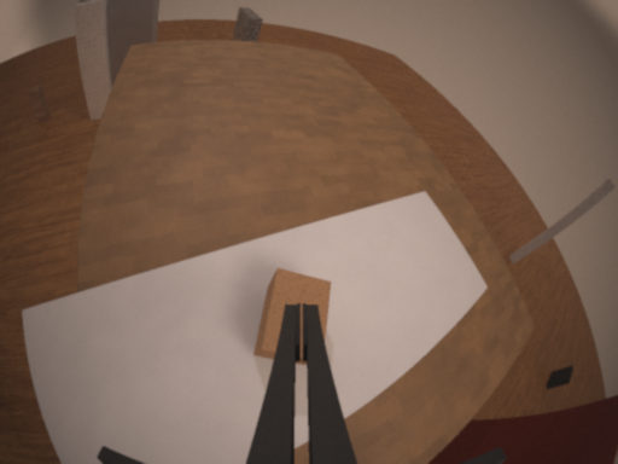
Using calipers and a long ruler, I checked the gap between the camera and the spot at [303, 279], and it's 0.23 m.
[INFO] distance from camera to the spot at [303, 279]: 0.23 m
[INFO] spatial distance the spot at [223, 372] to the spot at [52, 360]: 0.193 m
